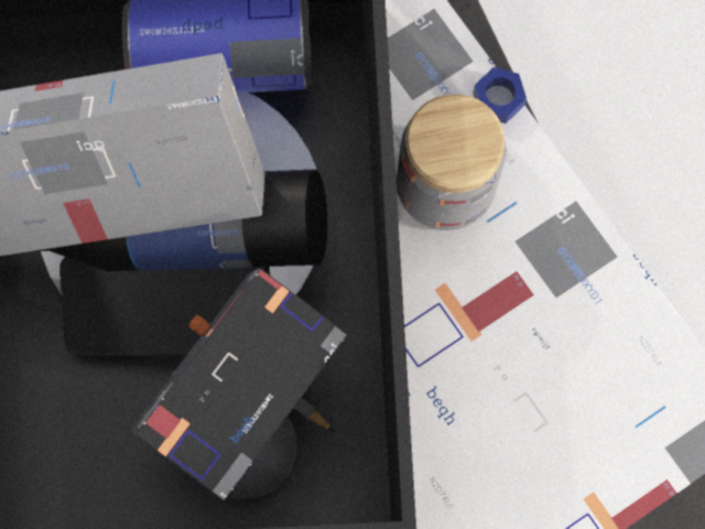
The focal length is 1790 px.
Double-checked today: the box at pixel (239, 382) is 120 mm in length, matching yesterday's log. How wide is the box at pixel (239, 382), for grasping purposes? ~67 mm
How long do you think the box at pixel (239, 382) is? 120 mm
